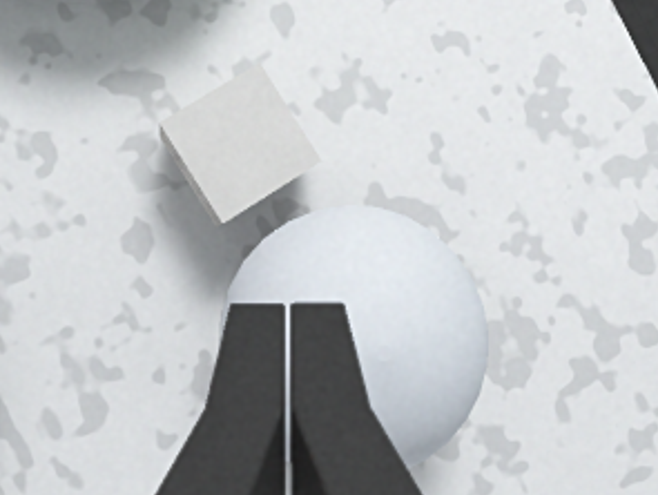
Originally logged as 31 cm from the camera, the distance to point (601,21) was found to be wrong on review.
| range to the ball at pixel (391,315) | 17 cm |
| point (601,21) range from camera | 24 cm |
